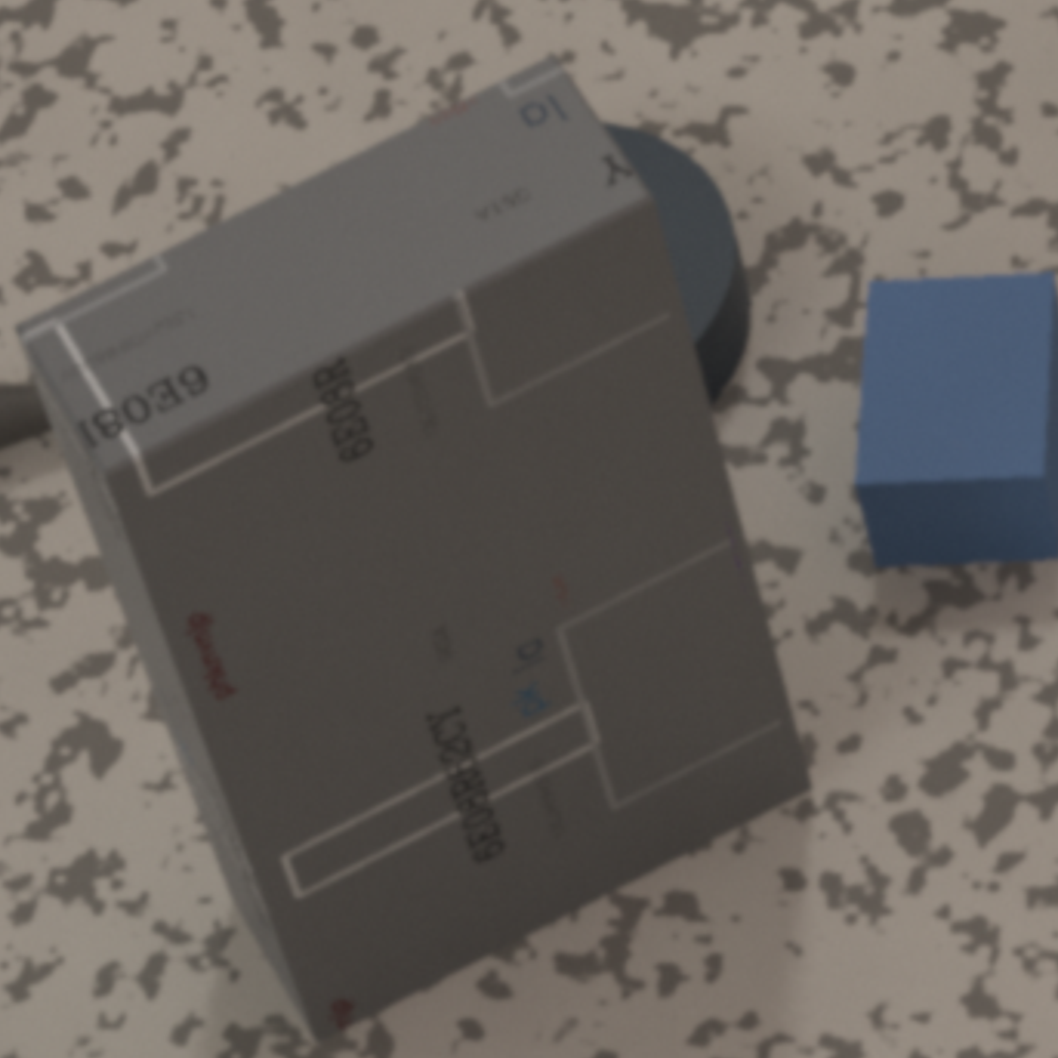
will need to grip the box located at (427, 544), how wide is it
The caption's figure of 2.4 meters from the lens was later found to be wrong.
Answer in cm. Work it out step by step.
Depth ~ 129.3 cm
Endpoints: (152, 690), (710, 412)
Size in the image = sqrt((710 - 152)**2 + (690 - 412)**2) = 623 px
Focal length ~ 7930 px
True size = depth * size in the image / focal length = 129.3 * 623 / 7930 = 10.2 cm
